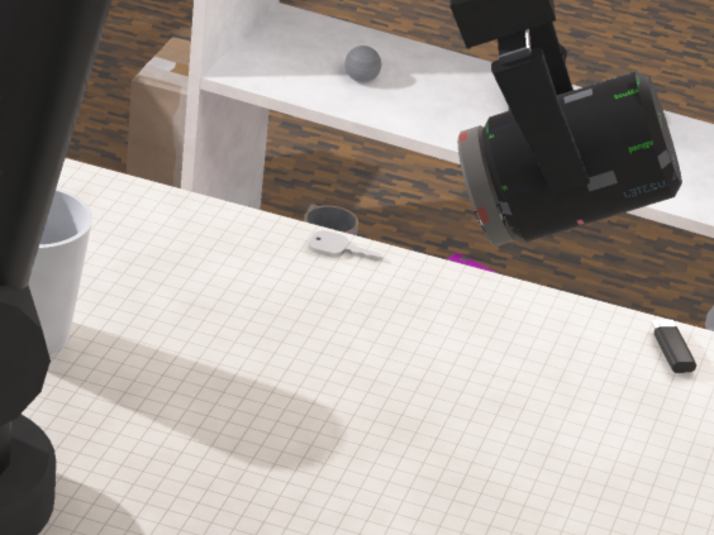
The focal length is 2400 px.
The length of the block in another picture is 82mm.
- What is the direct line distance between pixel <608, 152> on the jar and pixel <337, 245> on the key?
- approximately 354mm
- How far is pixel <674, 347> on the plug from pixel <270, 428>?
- approximately 283mm
